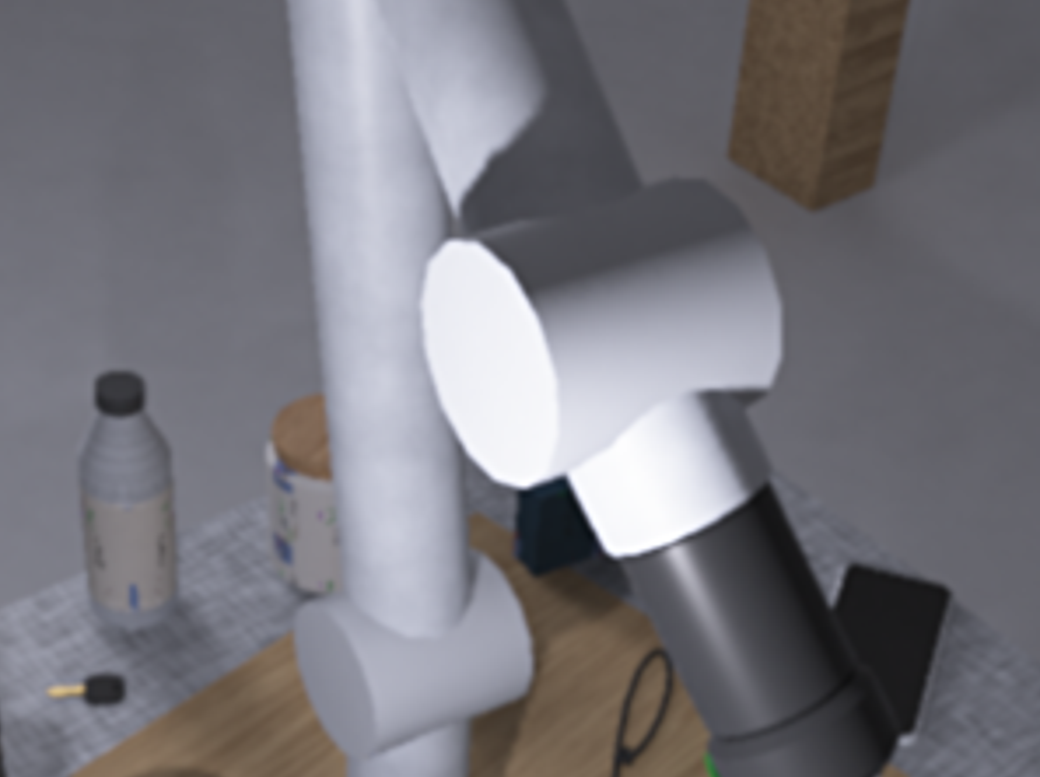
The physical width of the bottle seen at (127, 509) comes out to 6 cm.
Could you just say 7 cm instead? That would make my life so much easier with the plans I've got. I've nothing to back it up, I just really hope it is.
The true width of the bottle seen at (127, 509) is 6 cm.
